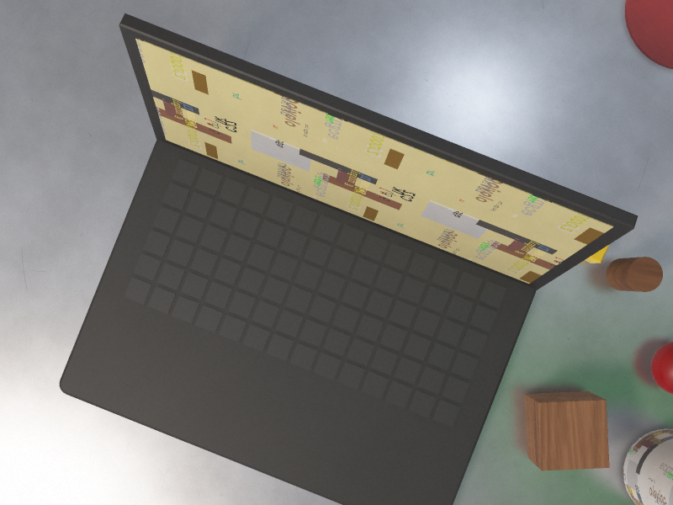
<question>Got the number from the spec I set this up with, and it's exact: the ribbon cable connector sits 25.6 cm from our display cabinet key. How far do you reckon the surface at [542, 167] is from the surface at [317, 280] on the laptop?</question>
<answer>My estimate is 19.2 cm.</answer>
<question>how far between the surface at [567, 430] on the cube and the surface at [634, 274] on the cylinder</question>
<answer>Estimated: 11.9 cm.</answer>
